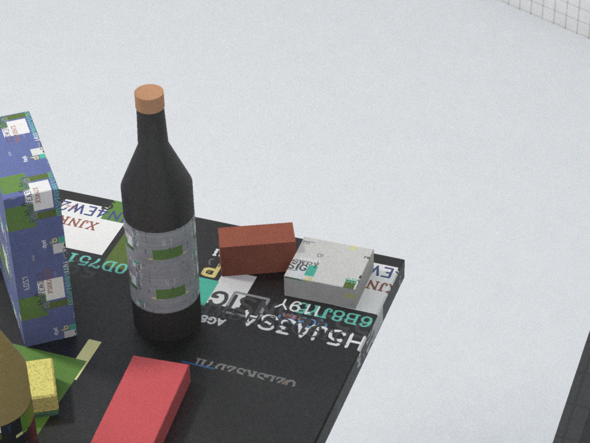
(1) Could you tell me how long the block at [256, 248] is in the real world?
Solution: 0.09 metres
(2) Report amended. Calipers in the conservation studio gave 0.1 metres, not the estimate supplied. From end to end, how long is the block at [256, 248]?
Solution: 0.1 metres
